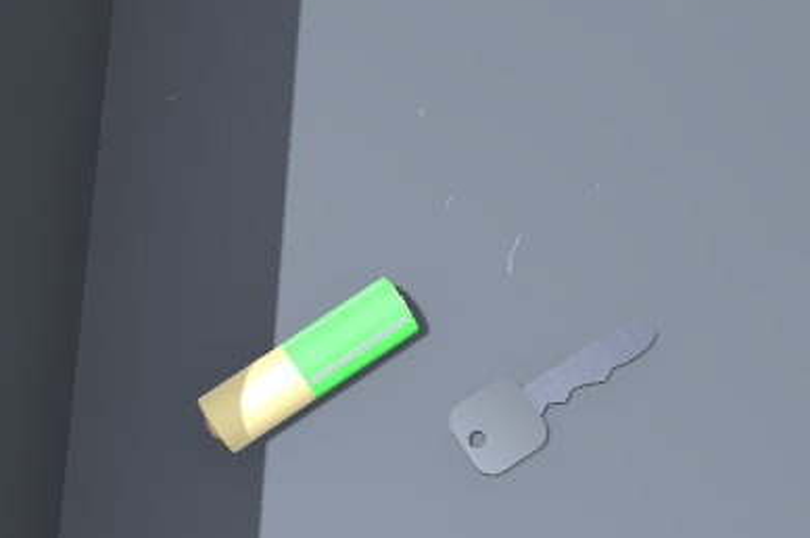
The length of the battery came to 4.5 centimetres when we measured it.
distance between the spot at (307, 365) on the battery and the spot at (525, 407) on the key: 4.4 centimetres.
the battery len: 4.5 centimetres.
